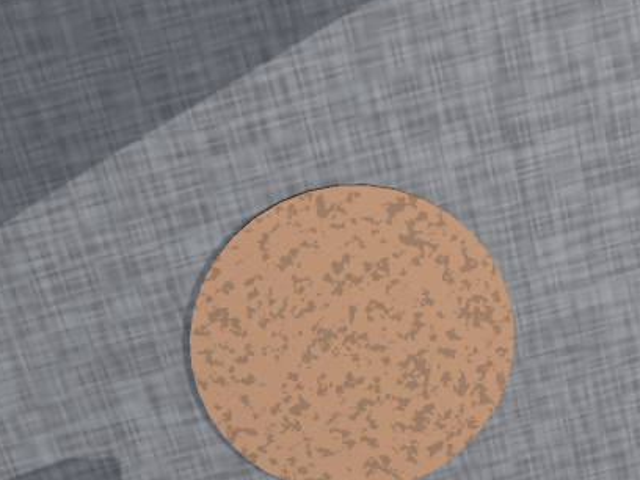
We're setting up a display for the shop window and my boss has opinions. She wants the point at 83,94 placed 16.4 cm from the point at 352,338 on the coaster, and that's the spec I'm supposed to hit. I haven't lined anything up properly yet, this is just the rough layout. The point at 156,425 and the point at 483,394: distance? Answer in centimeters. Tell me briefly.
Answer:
The distance is about 10.4 cm.
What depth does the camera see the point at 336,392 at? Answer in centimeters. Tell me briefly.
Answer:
The camera is 22.4 cm from the point at 336,392.
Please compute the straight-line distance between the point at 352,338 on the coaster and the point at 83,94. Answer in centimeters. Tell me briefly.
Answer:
Close to 10.6 cm.
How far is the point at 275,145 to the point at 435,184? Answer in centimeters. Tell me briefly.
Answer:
Close to 4.9 cm.
